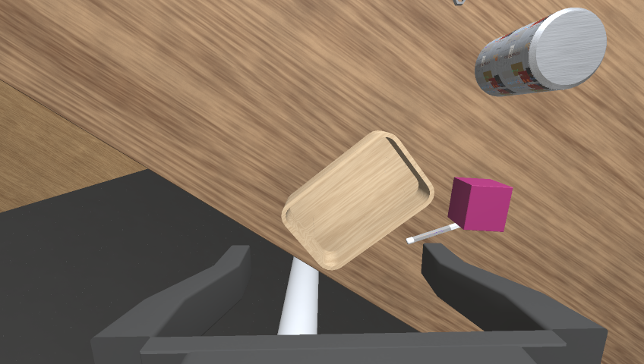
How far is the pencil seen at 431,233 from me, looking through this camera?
About 42.4 cm.
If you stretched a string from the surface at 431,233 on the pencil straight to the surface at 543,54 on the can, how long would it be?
About 25.4 cm.
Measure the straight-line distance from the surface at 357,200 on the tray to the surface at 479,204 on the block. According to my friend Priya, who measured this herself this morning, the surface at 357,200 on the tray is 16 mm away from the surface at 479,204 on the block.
About 15.9 cm, going by the photo. Is 16 mm a typo?
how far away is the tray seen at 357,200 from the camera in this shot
41.9 cm from the camera.
